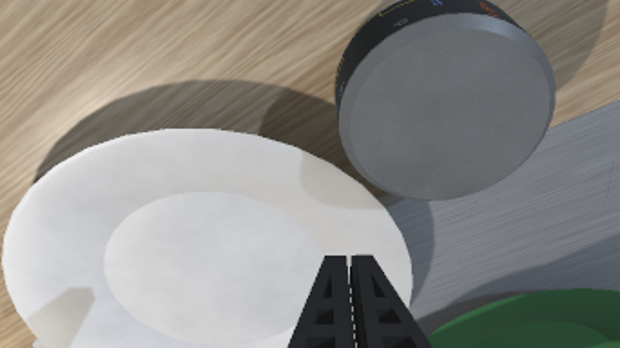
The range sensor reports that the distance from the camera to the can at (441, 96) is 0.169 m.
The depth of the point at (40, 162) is 0.219 m.
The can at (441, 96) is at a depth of 0.169 m.
